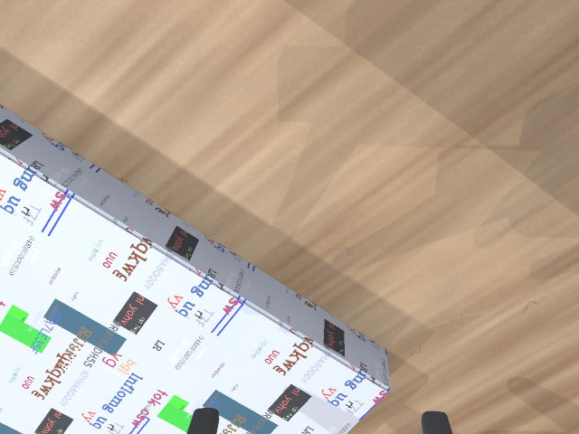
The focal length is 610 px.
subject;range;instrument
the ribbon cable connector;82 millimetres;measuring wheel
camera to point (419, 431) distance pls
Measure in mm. 220 millimetres
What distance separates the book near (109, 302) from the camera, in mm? 180 millimetres
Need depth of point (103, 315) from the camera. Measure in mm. 182 millimetres
